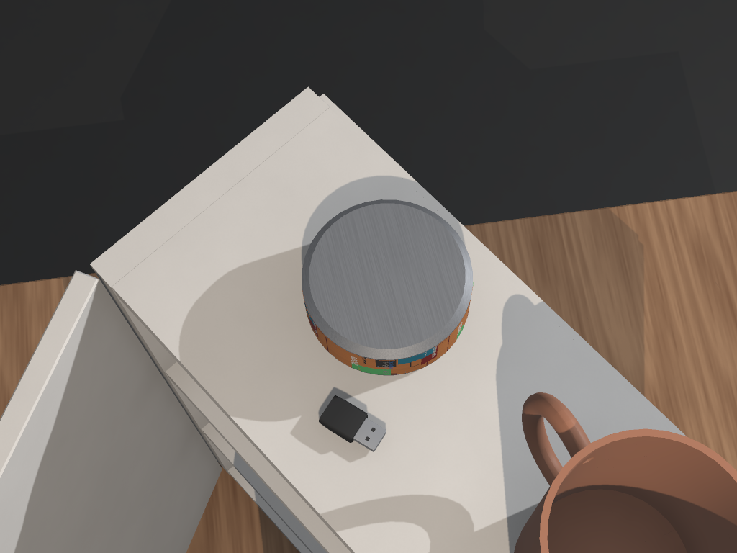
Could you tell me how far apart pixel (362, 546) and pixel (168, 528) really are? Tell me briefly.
About 421mm.

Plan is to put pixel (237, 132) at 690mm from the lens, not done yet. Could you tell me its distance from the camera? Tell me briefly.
It's about 2051mm away.

